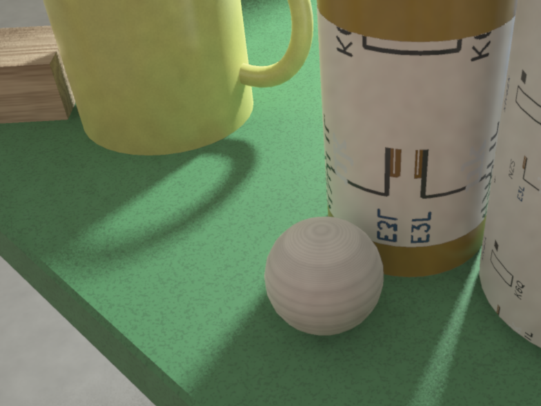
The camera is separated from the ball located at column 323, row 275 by 8.2 inches.
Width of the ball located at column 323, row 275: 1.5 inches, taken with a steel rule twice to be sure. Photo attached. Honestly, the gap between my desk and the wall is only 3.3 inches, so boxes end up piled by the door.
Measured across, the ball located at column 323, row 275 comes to 1.5 inches.
